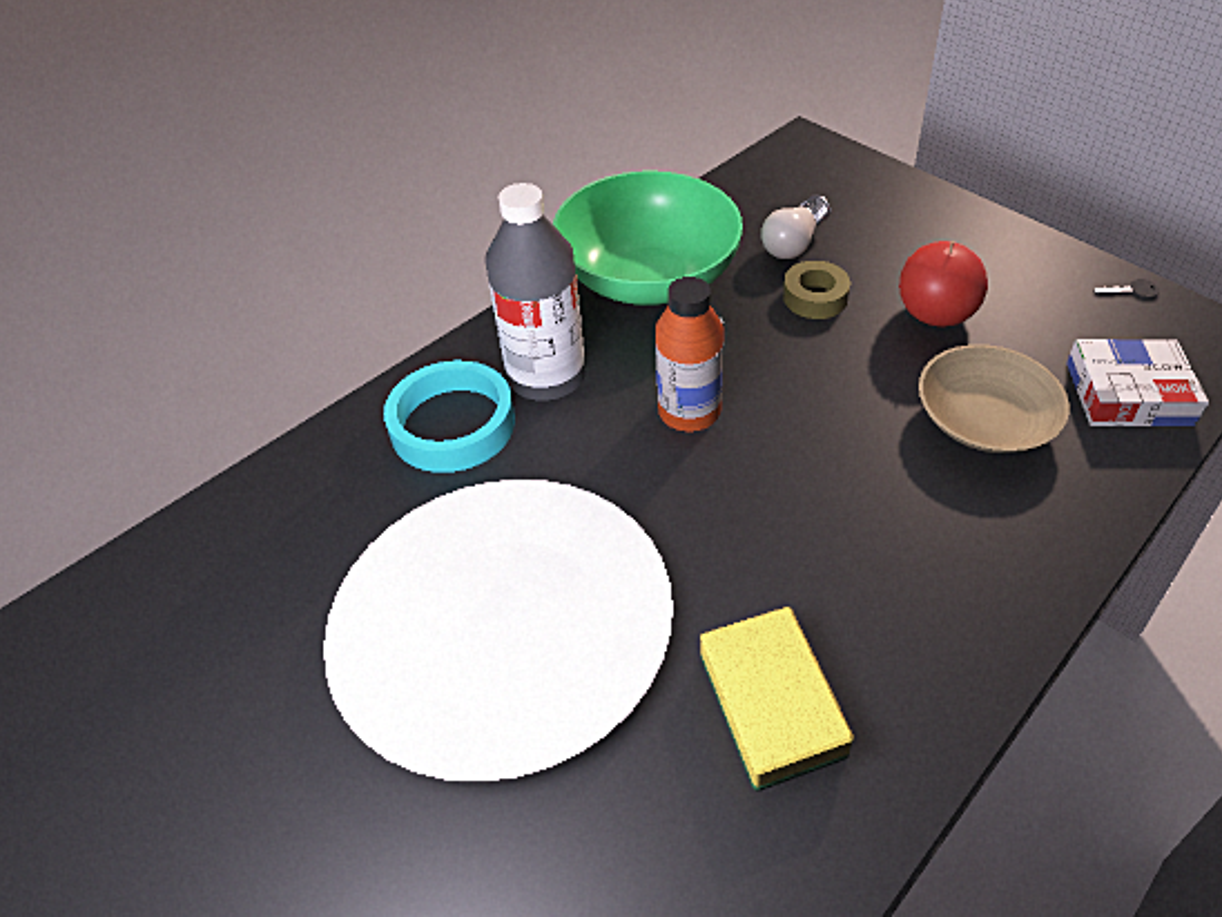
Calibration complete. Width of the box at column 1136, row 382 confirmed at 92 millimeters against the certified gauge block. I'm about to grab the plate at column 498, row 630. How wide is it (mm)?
218
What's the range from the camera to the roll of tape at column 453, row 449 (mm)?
726
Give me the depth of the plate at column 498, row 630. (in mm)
643
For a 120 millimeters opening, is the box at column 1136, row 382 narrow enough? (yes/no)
yes
